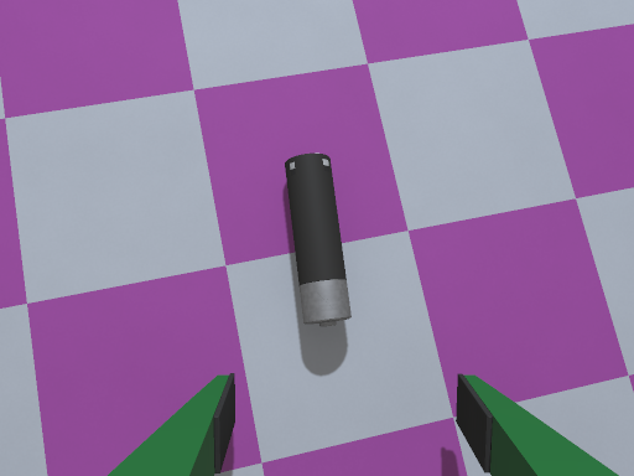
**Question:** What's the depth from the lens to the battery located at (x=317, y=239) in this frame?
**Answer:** about 0.165 m

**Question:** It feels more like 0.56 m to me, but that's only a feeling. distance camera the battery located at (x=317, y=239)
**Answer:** about 0.165 m

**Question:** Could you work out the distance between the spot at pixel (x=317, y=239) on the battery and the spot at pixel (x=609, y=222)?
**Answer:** about 0.101 m

